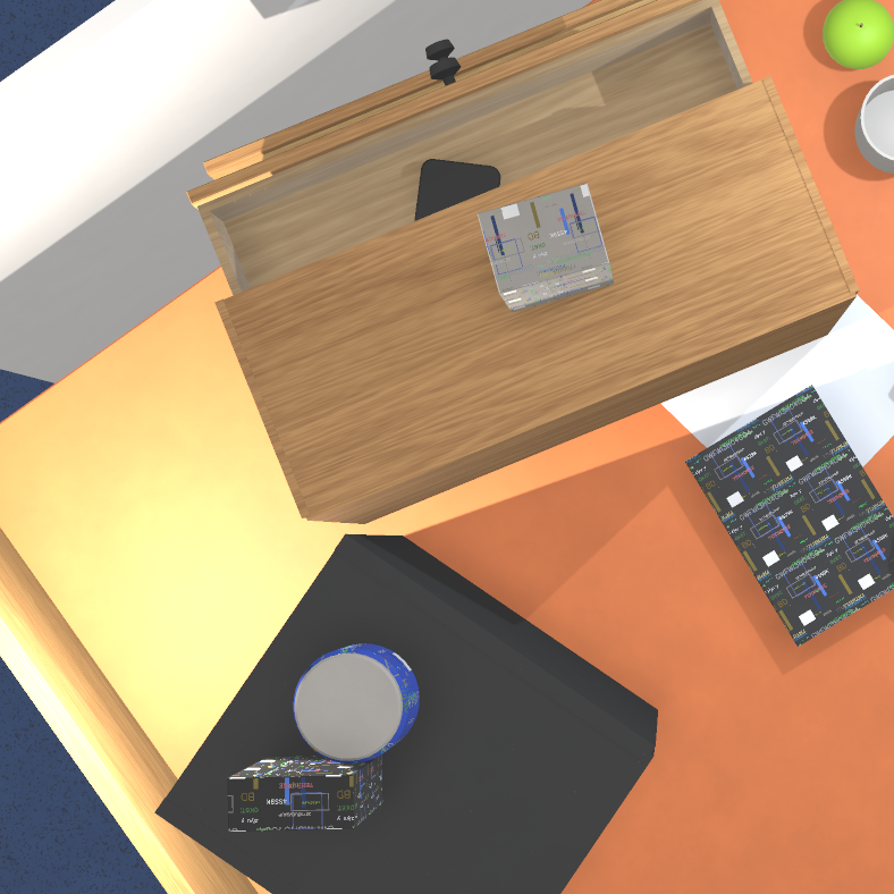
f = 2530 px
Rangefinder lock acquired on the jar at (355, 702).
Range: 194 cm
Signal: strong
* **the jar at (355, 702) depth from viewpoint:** 194 cm
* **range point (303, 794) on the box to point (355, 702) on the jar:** 10 cm
